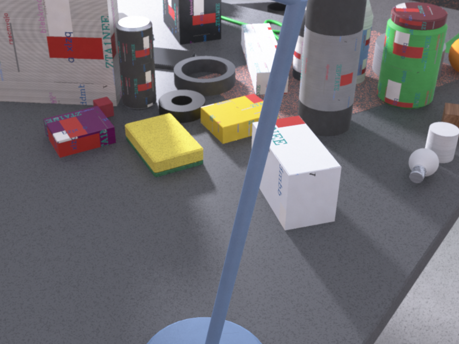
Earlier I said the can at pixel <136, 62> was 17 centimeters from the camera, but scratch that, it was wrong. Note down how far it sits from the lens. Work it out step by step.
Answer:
Actual size ≈ 5.2 cm
Edge pixels: (119, 64), (154, 61)
Size in the image = √((154 − 119)² + (64 − 61)²) = 35 px
Focal length ≈ 650 px
Distance from the camera = focal length × actual size ÷ size in the image = 650 × 5.2 ÷ 35 = 96.6 cm
